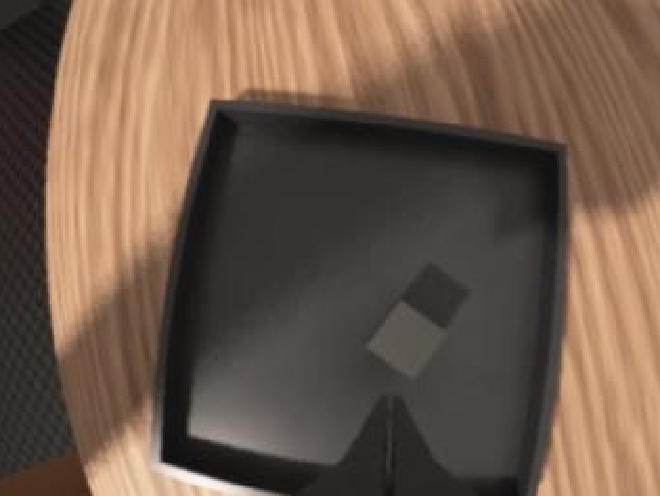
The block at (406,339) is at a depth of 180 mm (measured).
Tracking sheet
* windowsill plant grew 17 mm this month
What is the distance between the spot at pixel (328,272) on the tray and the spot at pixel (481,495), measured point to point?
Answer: ~150 mm
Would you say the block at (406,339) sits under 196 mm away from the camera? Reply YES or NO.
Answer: YES
